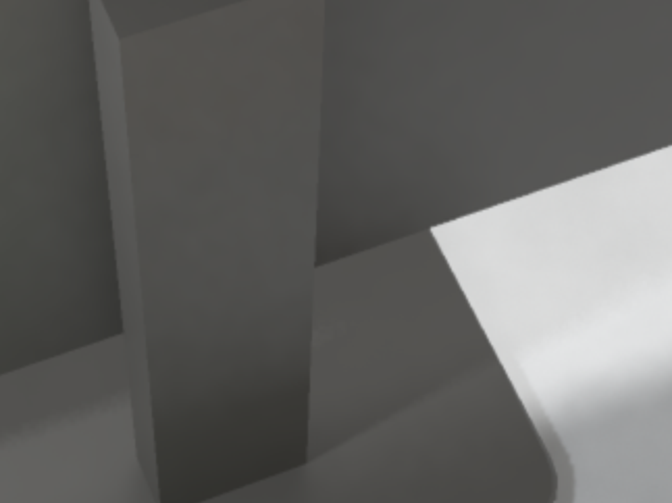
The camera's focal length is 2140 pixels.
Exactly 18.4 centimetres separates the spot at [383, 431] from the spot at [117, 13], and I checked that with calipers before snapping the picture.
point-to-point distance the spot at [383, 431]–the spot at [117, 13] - 18.4 centimetres
